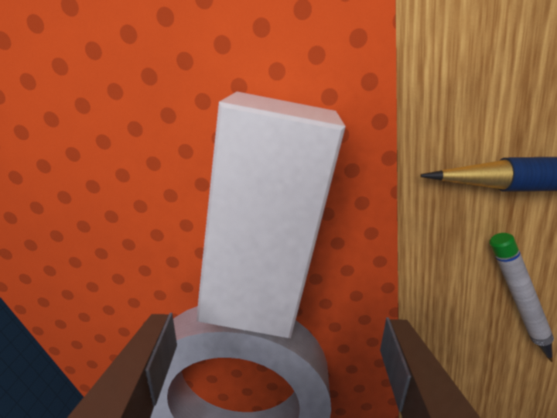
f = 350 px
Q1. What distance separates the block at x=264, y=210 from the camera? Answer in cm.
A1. 13 centimeters.

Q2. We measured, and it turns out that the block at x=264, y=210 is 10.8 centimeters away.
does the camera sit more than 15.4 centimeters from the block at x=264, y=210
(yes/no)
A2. No.

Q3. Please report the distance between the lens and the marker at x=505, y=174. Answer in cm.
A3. 12 centimeters.

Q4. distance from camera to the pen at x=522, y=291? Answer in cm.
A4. 14.1 centimeters.

